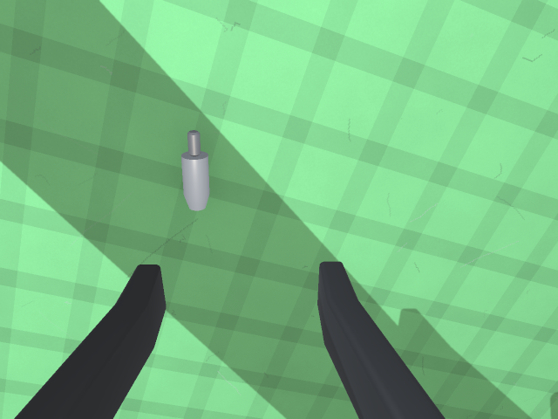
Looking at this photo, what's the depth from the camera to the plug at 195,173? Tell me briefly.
Approximately 0.198m.
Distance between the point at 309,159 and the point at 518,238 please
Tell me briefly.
Around 0.129m, point to point.
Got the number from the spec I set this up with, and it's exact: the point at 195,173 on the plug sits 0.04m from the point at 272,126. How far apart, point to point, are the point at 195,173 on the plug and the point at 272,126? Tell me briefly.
Straight line: 0.04m.
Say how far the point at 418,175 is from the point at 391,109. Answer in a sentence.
I get 0.037m.
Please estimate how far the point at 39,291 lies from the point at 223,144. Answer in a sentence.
I get 0.123m.
